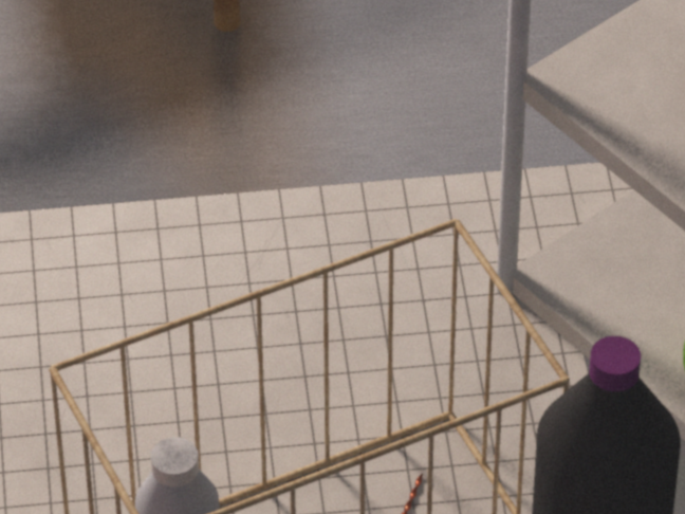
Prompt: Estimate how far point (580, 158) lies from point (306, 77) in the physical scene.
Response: about 1 ft

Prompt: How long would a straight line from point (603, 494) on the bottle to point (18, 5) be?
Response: about 5.8 ft

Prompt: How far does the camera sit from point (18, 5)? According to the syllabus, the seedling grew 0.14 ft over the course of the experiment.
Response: about 12.1 ft

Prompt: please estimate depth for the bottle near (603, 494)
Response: about 6.8 ft

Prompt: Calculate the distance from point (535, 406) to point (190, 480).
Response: about 1.1 ft

